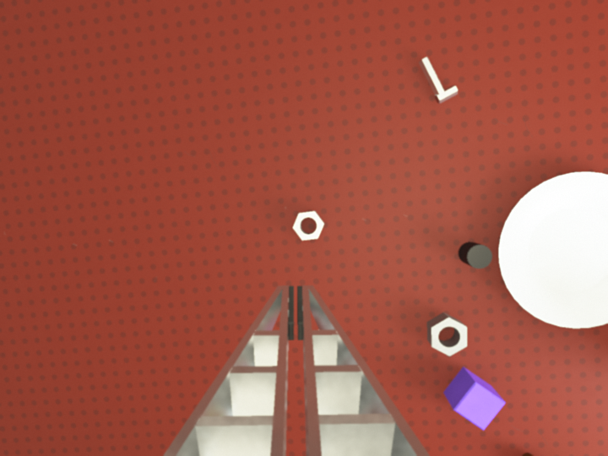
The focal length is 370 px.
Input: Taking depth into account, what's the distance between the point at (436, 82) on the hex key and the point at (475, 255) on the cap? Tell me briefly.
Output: Approximately 6.3 in.
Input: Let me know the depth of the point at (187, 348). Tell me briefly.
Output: Depth: 15 in.
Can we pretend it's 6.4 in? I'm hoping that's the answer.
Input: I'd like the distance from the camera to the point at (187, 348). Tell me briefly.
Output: Estimated at 15 in.
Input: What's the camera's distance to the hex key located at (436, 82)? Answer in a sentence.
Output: The hex key located at (436, 82) sits about 13.2 in away.
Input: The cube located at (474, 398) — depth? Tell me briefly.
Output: 13 in, roughly.
